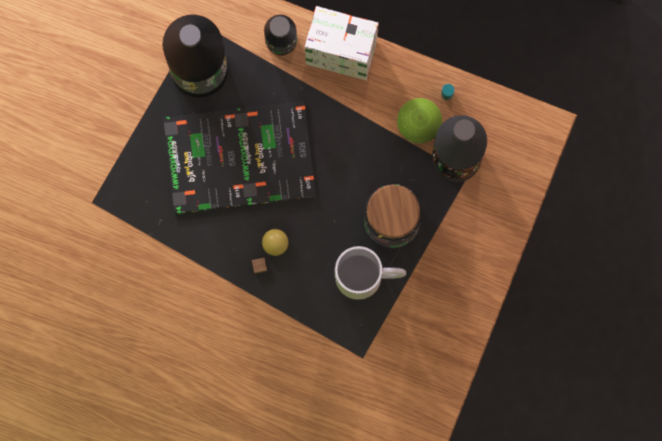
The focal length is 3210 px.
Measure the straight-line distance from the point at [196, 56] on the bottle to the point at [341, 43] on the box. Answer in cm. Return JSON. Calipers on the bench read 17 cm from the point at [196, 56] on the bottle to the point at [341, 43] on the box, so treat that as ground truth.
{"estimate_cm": 17}
